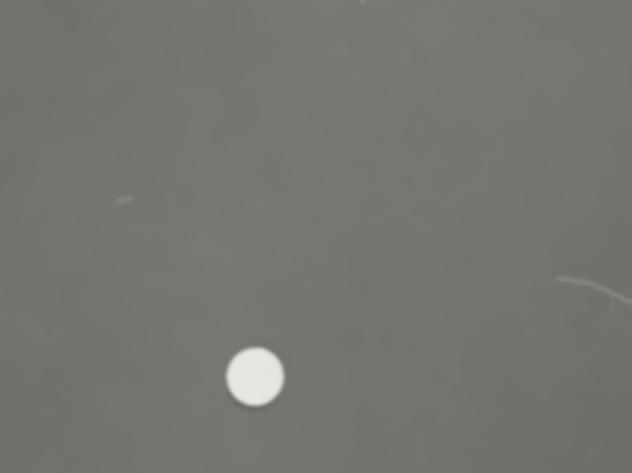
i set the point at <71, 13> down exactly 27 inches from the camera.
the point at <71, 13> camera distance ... 27 inches
